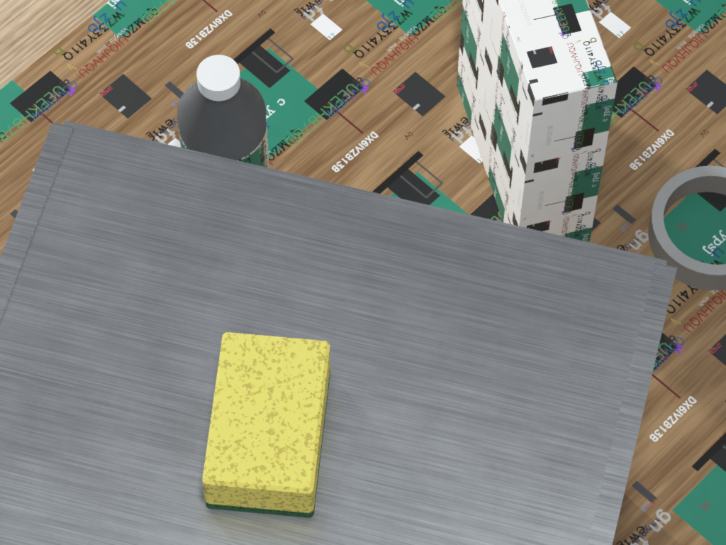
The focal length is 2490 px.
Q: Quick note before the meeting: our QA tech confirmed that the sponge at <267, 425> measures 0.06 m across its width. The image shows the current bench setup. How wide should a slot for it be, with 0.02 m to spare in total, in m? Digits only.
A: 0.08
